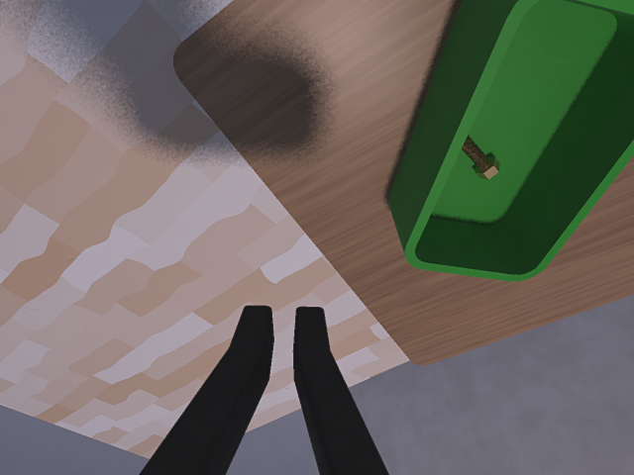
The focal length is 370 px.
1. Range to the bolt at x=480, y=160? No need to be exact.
23 centimeters
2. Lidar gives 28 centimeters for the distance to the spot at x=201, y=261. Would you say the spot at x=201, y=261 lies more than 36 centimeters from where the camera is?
no
